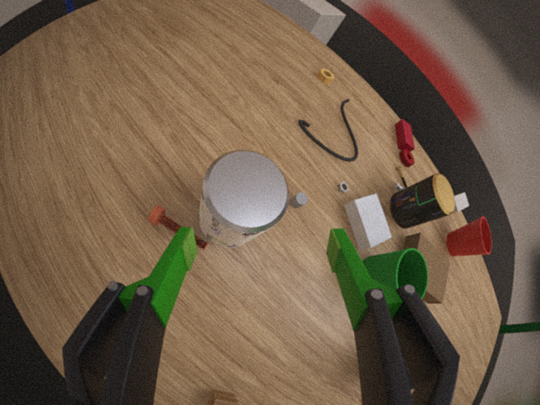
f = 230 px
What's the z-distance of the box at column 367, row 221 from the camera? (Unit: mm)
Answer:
Approximately 318 millimeters
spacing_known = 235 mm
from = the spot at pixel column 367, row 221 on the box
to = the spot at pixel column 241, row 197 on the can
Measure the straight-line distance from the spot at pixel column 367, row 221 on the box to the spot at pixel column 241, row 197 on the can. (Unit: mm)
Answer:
235 millimeters
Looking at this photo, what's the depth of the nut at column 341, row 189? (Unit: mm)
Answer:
Approximately 361 millimeters
